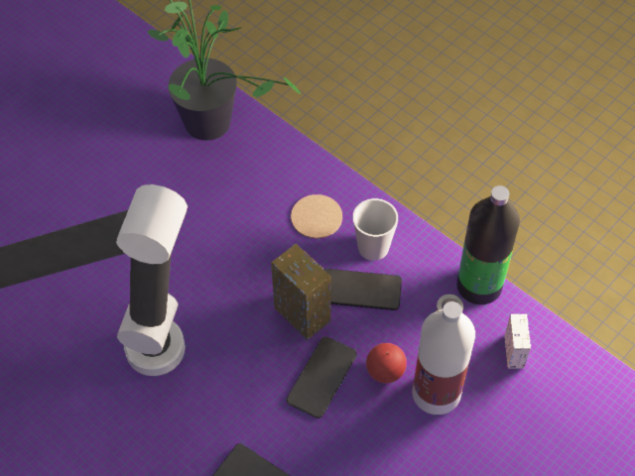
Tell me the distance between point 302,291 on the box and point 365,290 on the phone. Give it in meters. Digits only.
0.22

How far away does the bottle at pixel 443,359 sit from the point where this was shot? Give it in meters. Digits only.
1.91

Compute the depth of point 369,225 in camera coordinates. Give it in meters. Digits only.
2.27

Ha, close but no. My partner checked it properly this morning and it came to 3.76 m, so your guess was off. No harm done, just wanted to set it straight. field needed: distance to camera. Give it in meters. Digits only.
3.76

